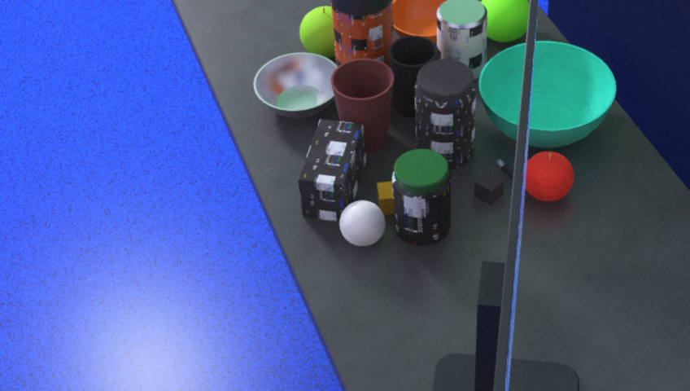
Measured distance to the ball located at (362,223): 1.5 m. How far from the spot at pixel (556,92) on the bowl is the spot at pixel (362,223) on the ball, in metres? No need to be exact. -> 0.4 m.
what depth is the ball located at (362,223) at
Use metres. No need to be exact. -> 1.5 m.
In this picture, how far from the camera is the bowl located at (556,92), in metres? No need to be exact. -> 1.7 m.
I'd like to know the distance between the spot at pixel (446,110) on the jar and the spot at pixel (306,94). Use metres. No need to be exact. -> 0.3 m.
